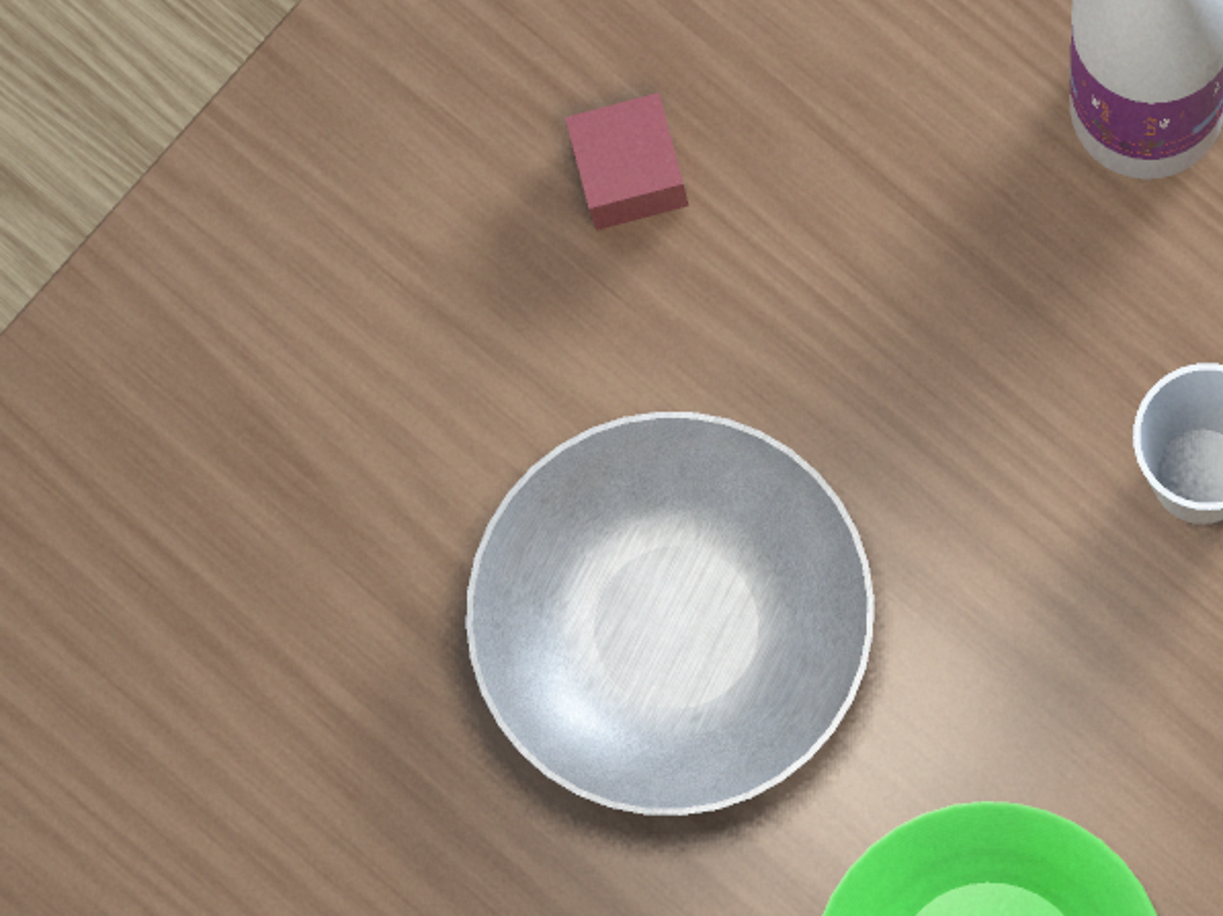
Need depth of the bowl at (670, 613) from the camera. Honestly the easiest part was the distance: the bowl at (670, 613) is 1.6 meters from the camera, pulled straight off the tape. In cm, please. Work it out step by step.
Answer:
Depth ≈ 160.0 cm, as given
No estimate is needed, so the answer is 160.0 cm.
